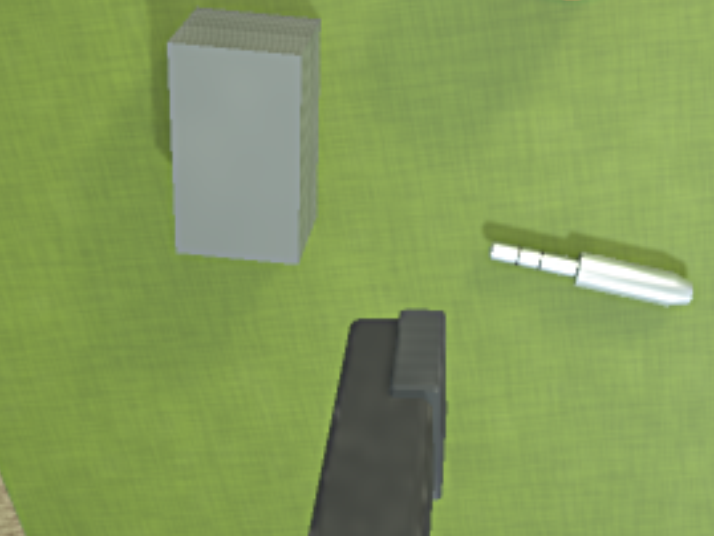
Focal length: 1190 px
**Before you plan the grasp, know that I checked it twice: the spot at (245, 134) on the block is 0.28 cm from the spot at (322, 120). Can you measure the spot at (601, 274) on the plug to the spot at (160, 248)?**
15.1 cm

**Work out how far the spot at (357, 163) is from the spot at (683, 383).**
14.1 cm

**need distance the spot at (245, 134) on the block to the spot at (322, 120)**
0.28 cm can't be right. It looks like about 3.7 cm.

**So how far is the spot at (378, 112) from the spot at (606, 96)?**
7.3 cm

